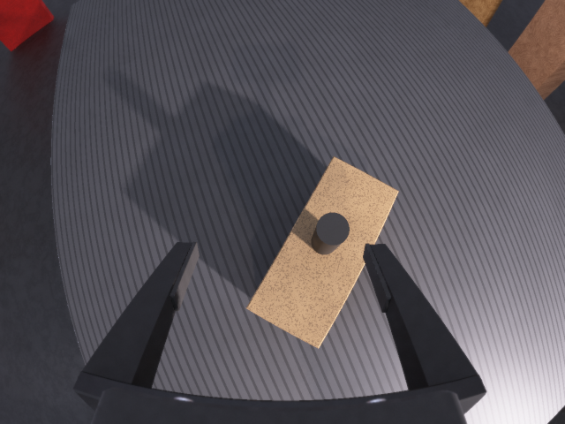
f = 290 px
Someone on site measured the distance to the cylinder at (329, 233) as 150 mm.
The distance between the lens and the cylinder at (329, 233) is 150 mm.
